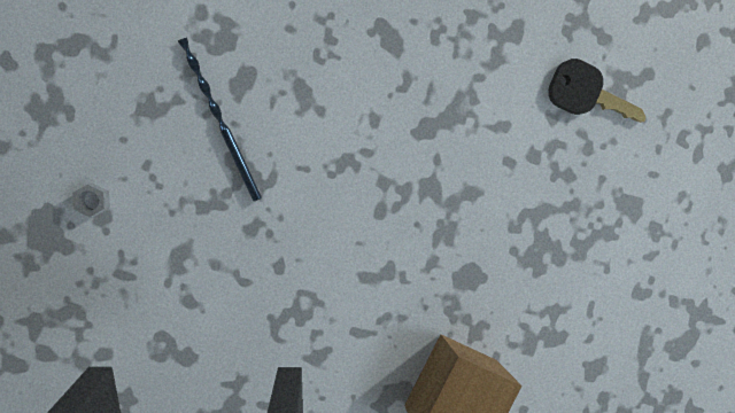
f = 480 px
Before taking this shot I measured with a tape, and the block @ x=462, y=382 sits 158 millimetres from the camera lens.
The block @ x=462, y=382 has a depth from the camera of 158 millimetres.
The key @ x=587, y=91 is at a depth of 174 millimetres.
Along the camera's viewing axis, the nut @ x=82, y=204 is 156 millimetres out.
